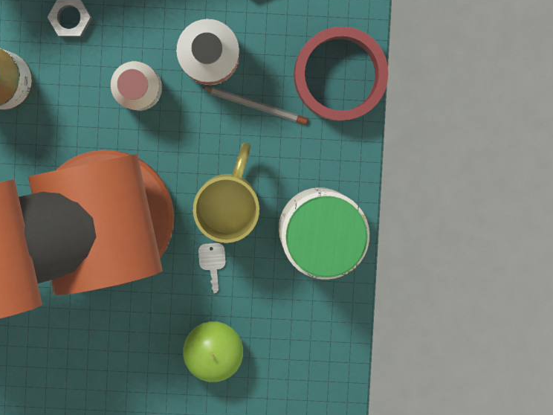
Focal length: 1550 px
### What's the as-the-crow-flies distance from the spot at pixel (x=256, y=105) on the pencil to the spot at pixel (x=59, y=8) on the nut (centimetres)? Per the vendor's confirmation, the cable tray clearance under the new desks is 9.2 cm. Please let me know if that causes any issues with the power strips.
Around 23 cm.

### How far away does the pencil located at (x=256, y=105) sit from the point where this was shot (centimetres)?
163 cm.

